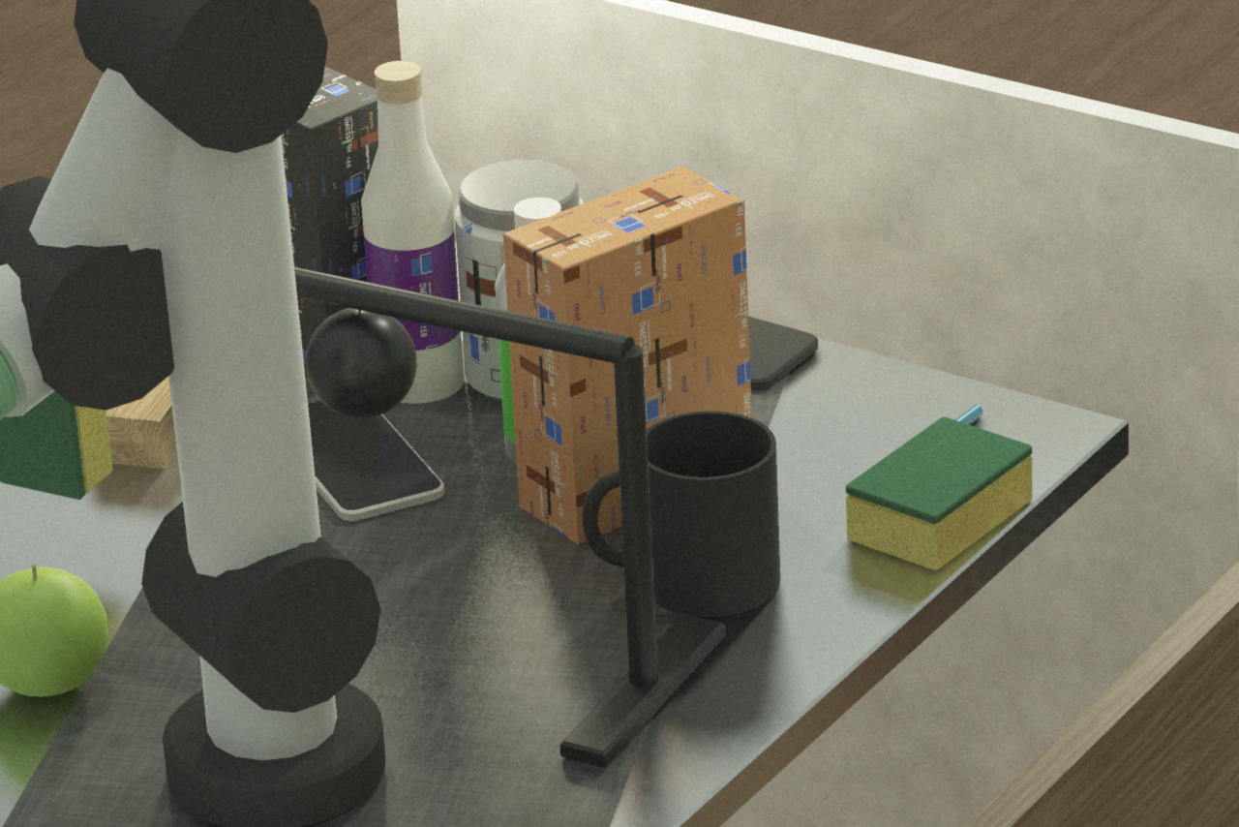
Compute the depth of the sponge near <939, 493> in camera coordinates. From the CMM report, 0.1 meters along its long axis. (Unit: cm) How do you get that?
Physical size = 10.0 cm (given)
Edge pixels: (866, 545), (1014, 439)
Apparent size = sqrt((1014 - 866)^2 + (545 - 439)^2) = 182 px
Focal length: about 4940 px
Depth = focal length * physical size / apparent size = 4940 * 10.0 / 182 = 271.4 cm
